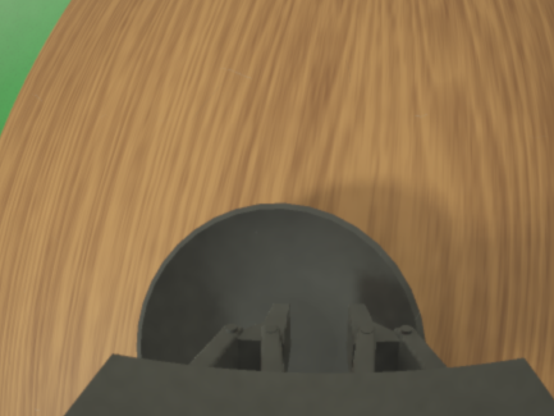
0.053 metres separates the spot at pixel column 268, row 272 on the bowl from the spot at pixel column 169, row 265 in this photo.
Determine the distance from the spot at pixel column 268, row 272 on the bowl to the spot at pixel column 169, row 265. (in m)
The answer is 0.053 metres.
